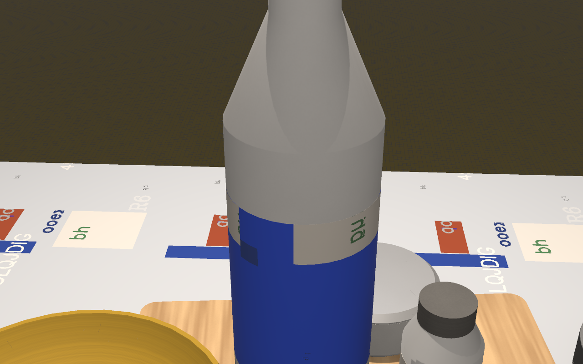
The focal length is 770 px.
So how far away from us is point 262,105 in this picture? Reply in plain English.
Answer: The camera is separated from point 262,105 by 0.328 m.
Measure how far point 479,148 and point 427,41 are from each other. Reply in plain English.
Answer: Straight-line distance, point 479,148 to point 427,41: 1.024 m.
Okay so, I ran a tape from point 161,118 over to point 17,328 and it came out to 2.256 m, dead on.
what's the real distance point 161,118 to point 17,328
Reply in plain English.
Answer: The 3D distance between point 161,118 and point 17,328 comes to 2.256 m.
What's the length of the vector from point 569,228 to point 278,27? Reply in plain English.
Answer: A string stretched from point 569,228 to point 278,27 would measure 0.375 m.
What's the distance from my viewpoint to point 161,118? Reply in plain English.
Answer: The camera depth at point 161,118 is 2.657 m.
